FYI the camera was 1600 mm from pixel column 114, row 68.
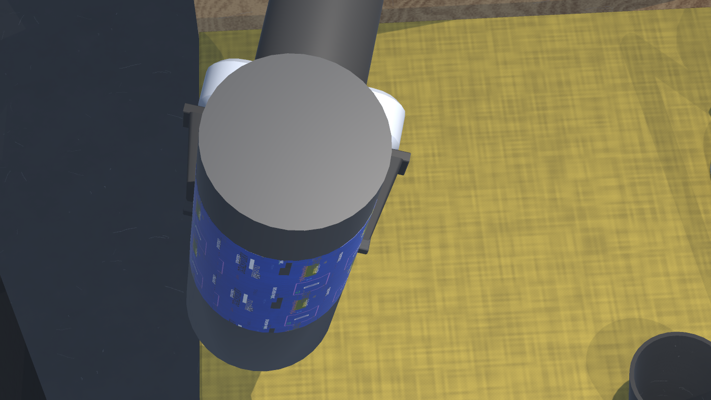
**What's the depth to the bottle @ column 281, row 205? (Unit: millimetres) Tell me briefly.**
It's 487 mm away.

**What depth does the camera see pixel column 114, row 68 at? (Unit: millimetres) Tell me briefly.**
I'll go with the given 1600 mm.

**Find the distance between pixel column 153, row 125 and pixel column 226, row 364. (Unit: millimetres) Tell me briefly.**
Straight line: 793 mm.

